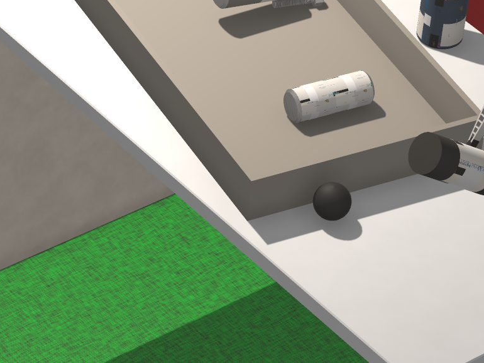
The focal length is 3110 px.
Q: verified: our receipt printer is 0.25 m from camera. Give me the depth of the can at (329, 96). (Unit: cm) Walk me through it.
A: Physical size ≈ 14.1 cm
Endpoints: (285, 108), (373, 84)
Size in pixels = √((373 − 285)² + (108 − 84)²) = 91 px
Depth = focal length × physical size ÷ size in pixels = 3110 × 14.1 ÷ 91 = 481.9 cm
